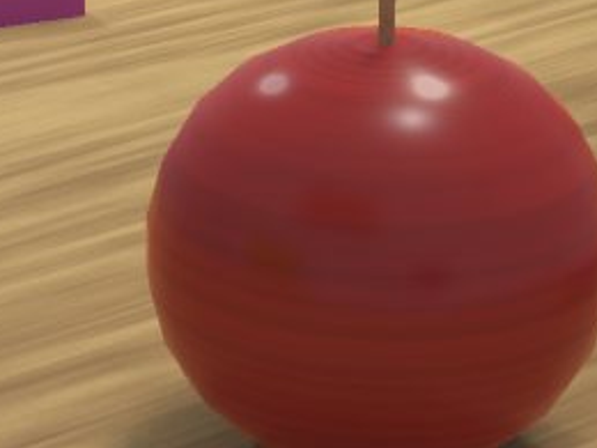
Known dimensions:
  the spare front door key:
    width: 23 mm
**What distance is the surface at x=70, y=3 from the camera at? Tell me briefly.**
Roughly 652 mm.

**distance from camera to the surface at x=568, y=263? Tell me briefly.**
Somewhere near 411 mm.

